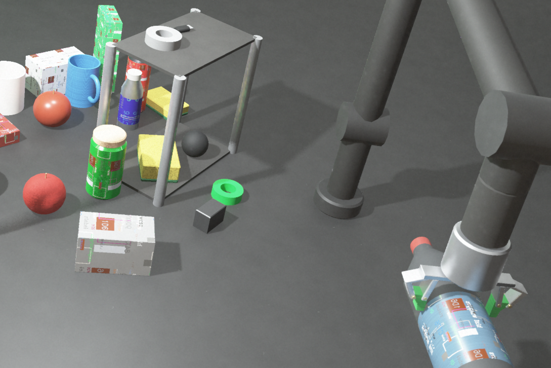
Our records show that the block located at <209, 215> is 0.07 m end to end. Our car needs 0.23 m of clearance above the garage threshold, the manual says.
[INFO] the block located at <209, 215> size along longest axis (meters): 0.07
